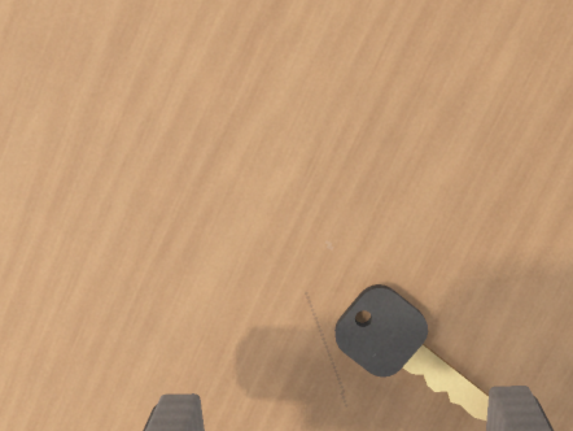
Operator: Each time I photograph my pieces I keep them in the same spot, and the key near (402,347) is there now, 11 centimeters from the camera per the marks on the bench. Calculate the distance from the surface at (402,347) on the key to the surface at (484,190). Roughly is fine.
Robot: 3 centimeters
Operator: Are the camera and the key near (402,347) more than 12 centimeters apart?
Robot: no
